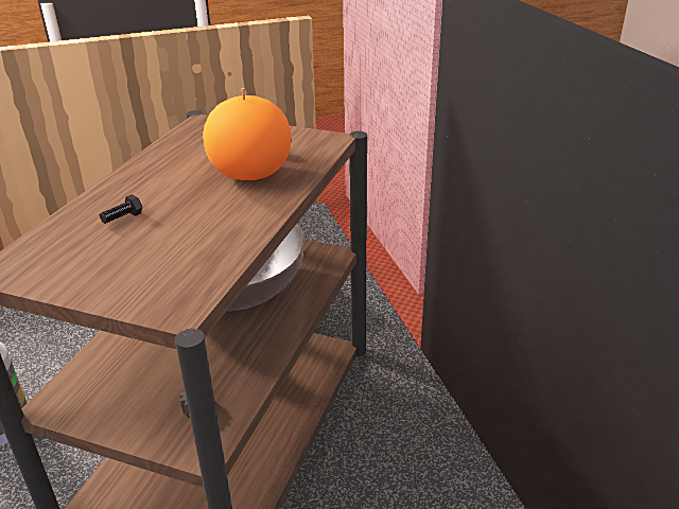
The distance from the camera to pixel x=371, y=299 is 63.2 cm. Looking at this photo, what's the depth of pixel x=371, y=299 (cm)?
63.2 cm
